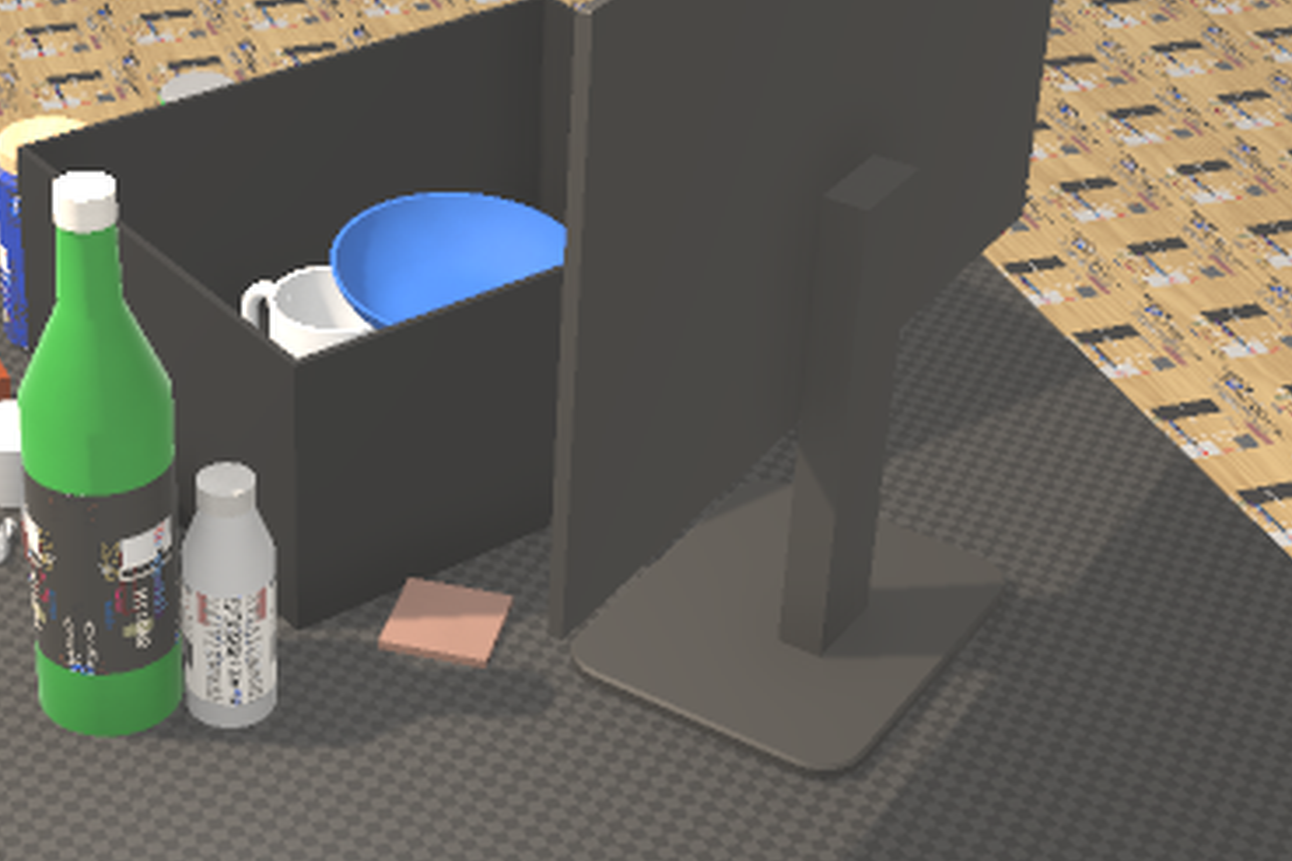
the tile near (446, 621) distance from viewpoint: 1.45 meters
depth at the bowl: 1.61 meters
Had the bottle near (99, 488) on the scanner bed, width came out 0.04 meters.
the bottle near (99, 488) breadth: 0.04 meters
